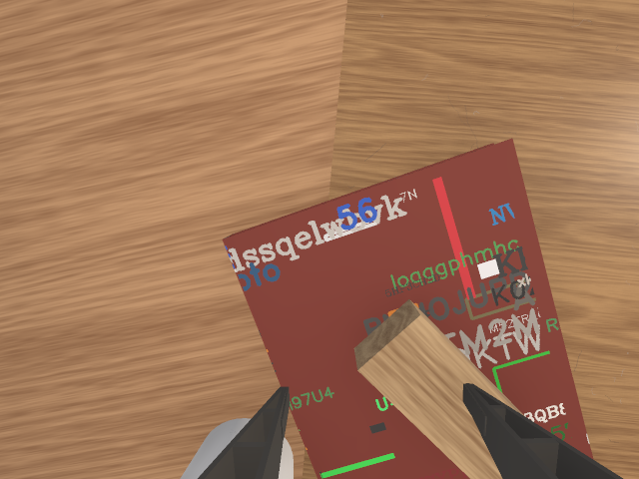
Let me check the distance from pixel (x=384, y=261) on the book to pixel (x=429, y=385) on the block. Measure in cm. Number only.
5.3
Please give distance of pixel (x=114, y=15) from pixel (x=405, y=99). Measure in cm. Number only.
13.5
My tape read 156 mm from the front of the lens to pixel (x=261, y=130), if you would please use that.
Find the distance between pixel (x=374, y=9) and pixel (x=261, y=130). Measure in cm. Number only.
7.1
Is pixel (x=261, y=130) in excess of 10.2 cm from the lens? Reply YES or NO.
YES
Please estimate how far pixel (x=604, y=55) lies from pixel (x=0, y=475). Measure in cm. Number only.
37.4
